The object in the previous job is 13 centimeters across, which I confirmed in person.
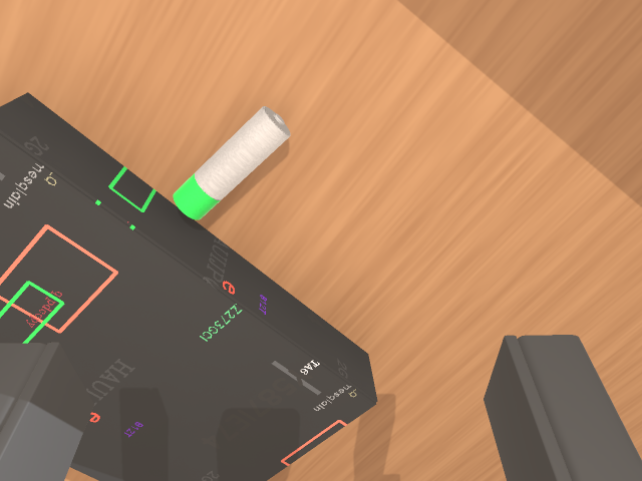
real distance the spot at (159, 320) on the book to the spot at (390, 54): 13.2 centimeters
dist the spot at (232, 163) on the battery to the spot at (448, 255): 10.5 centimeters
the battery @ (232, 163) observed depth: 17.9 centimeters
